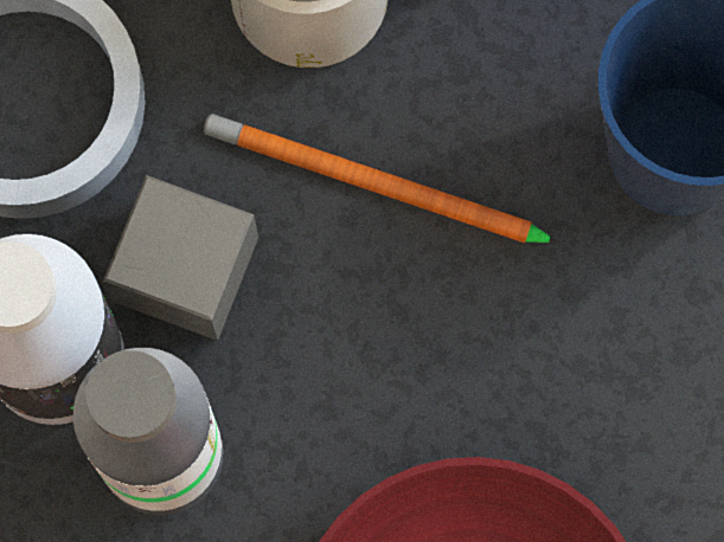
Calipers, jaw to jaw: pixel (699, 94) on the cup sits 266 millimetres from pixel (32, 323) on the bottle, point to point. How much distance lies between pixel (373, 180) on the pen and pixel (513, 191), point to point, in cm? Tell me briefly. I get 4.9 centimetres.
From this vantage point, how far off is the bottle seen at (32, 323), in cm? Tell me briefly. 86.5 centimetres from the camera.
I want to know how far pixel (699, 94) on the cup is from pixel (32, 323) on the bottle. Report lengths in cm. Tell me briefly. It's 26.6 centimetres, as stated.
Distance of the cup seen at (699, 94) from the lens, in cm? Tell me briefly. 99.9 centimetres.
